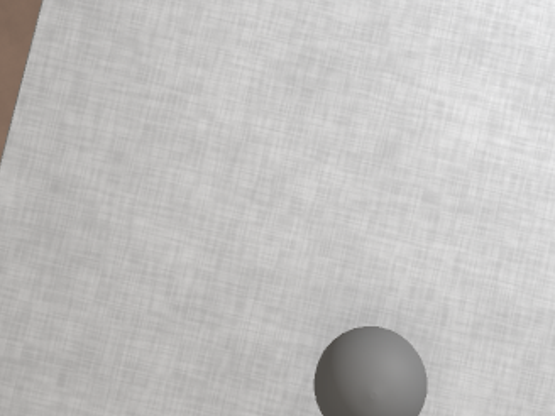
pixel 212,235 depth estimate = 44.6 cm
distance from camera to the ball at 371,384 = 36.6 cm
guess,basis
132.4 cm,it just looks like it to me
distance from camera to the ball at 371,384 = 36.6 cm
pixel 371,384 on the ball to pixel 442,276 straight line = 10 cm
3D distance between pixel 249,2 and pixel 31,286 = 23.1 cm
